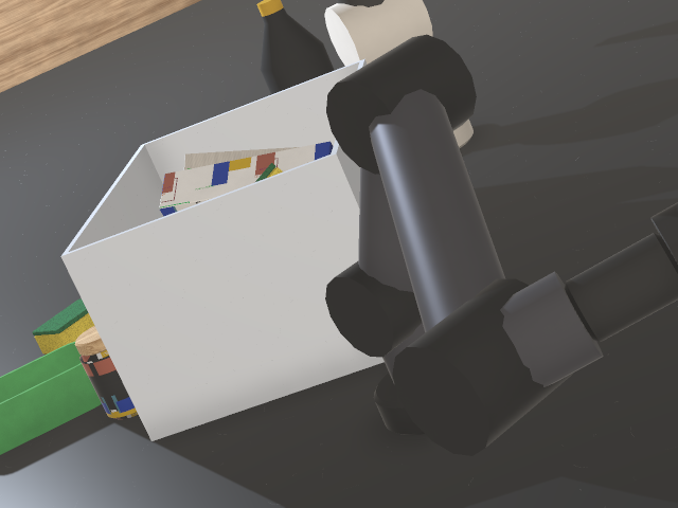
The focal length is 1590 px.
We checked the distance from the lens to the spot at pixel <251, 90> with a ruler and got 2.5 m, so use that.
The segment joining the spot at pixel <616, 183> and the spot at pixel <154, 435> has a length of 0.46 m.
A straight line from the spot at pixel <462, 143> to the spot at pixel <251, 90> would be 0.85 m long.
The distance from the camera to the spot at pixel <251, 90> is 2.5 m.
